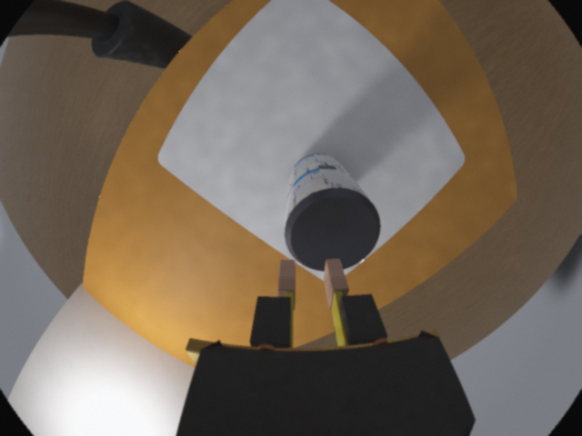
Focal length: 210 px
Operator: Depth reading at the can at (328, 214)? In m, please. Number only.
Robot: 0.126
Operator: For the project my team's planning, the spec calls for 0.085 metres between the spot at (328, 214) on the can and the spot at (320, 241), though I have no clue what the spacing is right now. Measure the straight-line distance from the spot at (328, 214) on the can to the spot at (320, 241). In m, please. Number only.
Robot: 0.02
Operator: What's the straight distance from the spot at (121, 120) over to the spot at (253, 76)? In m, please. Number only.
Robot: 1.235
